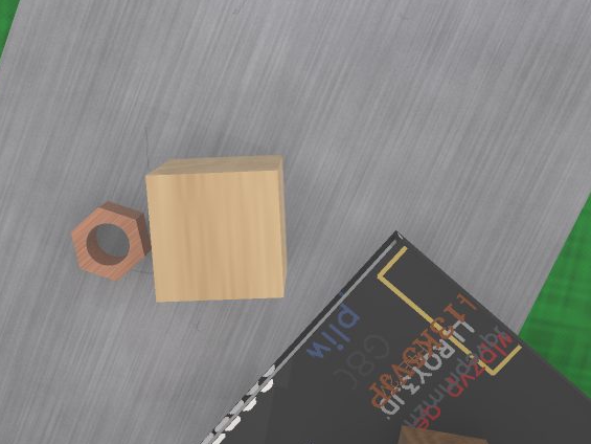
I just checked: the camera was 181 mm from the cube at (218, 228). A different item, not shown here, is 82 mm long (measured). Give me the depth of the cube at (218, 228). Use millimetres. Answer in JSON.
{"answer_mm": 181}
